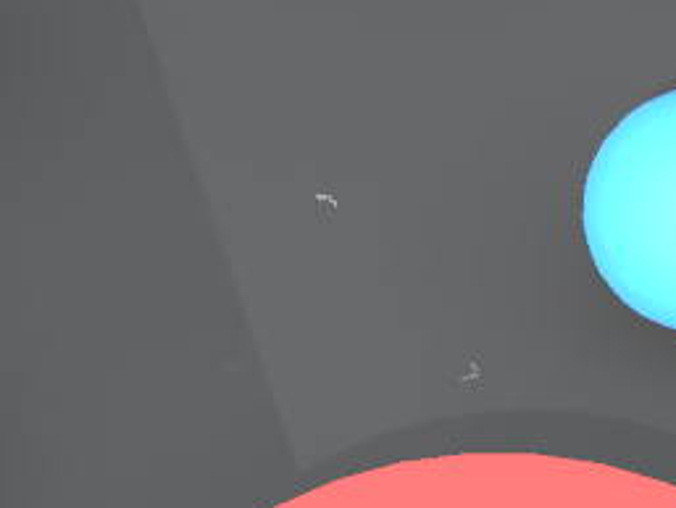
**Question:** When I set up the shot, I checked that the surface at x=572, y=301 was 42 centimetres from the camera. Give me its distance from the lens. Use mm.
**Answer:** 420 mm

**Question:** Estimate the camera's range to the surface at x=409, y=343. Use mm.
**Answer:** about 415 mm

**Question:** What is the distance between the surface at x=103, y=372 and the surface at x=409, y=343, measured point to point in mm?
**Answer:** about 49 mm

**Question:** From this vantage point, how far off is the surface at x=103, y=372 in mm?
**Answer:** about 412 mm

